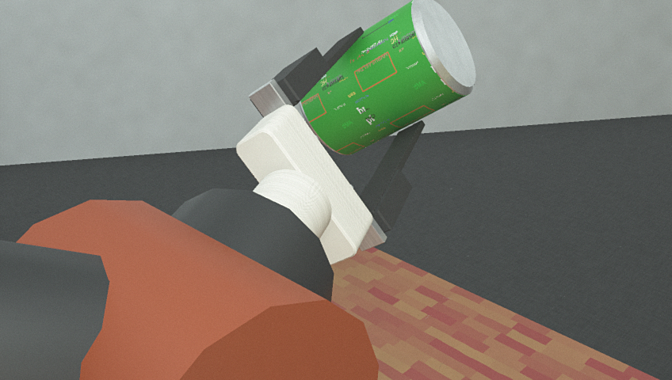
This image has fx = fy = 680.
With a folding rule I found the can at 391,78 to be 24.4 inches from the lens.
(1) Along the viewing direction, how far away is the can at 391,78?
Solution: 24.4 inches.
